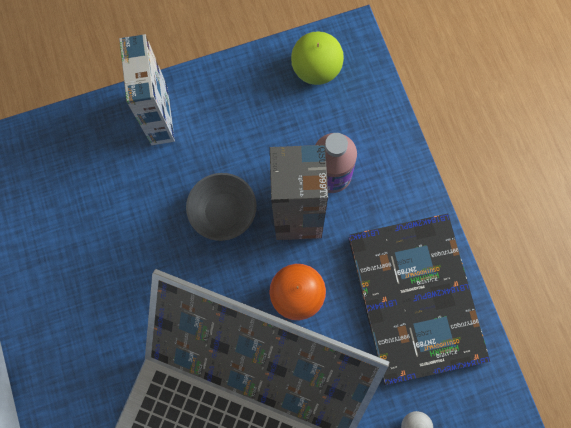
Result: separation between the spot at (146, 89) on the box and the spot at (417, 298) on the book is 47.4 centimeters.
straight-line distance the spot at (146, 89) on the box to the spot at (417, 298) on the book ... 47.4 centimeters
